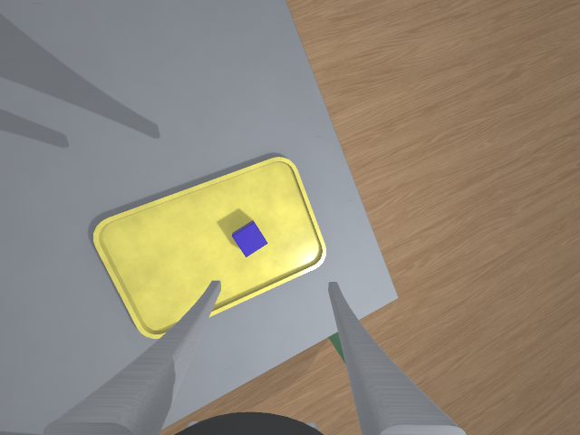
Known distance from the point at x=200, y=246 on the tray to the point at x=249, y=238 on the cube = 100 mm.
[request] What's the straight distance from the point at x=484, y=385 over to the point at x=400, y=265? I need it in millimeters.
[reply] 1103 mm
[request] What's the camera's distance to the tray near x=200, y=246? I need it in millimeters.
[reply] 446 mm
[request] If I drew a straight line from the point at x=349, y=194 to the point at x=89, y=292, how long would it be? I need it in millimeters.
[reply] 508 mm
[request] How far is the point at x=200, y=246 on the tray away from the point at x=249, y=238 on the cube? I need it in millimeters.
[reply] 100 mm
